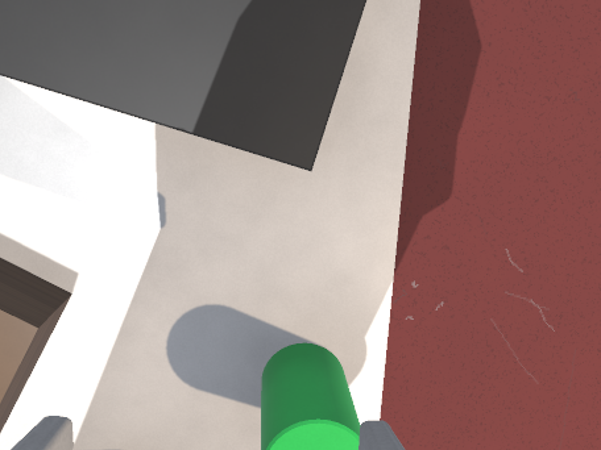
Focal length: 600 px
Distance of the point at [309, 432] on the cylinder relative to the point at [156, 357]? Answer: around 8.9 centimeters
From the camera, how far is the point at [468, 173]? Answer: around 24.9 centimeters
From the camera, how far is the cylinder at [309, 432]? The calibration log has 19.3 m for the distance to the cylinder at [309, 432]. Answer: That 19.3 m doesn't fit this picture. I'd estimate 19.3 centimeters.
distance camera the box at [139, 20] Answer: around 20.5 centimeters
